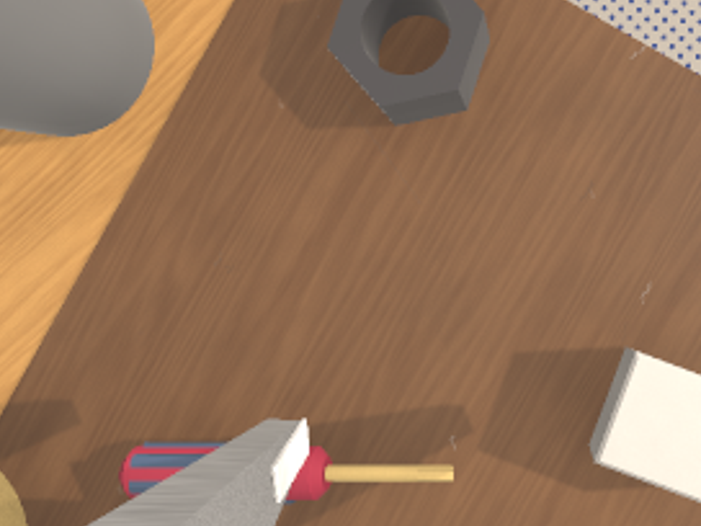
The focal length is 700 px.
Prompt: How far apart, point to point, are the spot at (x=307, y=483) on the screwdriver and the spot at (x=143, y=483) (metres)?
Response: 0.048

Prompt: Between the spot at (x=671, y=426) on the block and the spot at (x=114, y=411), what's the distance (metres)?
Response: 0.169

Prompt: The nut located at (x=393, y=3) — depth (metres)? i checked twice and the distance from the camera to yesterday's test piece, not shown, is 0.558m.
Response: 0.211

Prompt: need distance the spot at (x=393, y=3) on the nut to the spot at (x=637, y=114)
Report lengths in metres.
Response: 0.078

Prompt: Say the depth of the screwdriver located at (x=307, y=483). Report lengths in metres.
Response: 0.203

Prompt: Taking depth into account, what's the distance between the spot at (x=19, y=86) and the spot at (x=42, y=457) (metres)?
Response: 0.114

